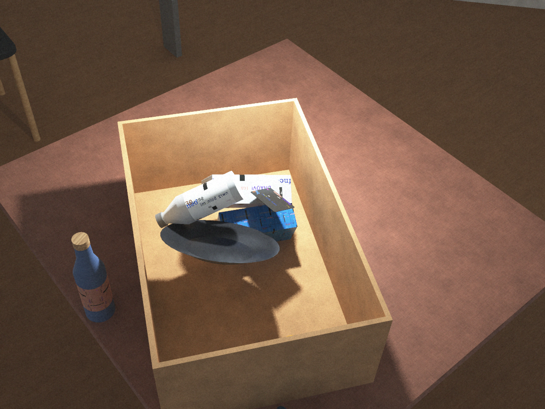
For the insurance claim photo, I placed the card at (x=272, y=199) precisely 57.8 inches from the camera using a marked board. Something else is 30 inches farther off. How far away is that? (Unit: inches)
87.8 inches.
